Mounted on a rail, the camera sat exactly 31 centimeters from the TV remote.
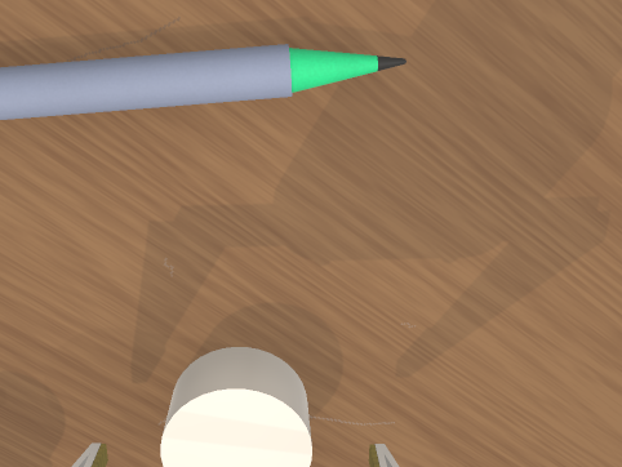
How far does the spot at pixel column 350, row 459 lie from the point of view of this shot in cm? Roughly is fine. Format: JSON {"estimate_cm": 21}
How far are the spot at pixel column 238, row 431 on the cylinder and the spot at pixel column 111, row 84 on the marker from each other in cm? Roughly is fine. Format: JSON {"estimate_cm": 10}
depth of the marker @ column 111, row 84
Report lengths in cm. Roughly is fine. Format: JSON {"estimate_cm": 15}
